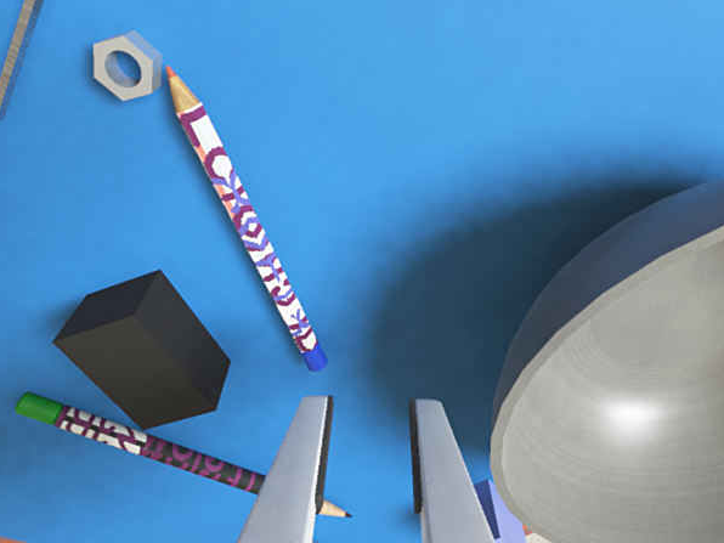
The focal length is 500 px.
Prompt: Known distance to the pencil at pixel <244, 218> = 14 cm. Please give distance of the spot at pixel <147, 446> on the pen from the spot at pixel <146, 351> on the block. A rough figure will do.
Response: ~7 cm

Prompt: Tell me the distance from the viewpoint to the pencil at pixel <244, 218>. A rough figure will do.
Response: 14 cm

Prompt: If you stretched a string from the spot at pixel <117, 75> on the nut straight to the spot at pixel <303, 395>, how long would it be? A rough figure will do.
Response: ~12 cm

